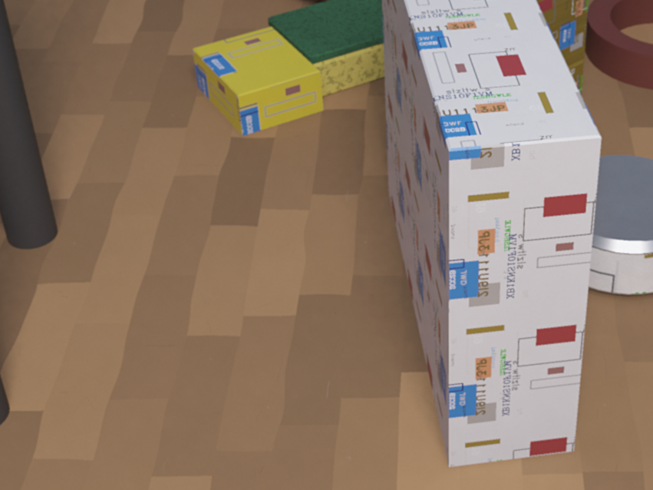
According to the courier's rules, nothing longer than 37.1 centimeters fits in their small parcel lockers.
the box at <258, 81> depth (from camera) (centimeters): 75.8
